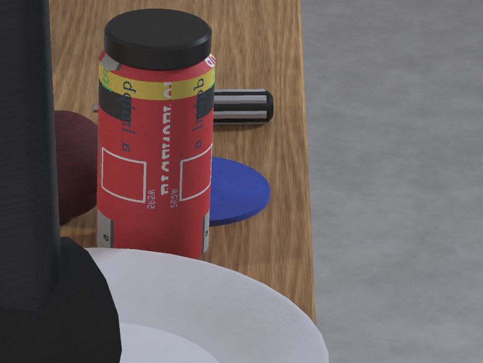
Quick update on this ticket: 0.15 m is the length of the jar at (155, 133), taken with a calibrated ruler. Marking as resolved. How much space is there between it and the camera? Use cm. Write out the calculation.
True span ≈ 15.0 cm (your figure)
Endpoints: (150, 250), (159, 9)
Span in pixels = √((159 - 150)² + (250 - 9)²) = 241 px
Focal length ≈ 2490 px
Distance from the camera = focal length · true span / span in pixels = 2490 · 15.0 / 241 = 155.0 cm
